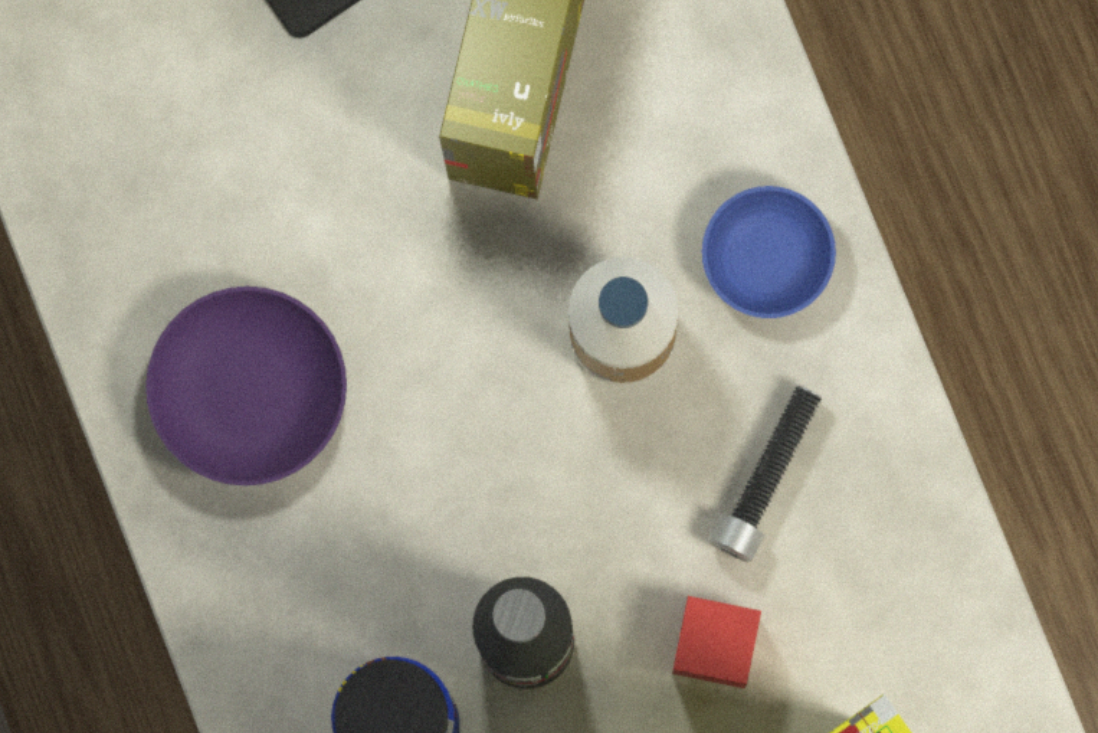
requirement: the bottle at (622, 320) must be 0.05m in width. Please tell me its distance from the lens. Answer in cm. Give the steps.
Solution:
True size ~ 6.6 cm
Endpoints: (569, 321), (677, 321)
Size in the image = 677 - 569 = 108 px
Focal length ~ 4360 px
Distance from the camera = focal length * true size / size in the image = 4360 * 6.6 / 108 = 266.4 cm
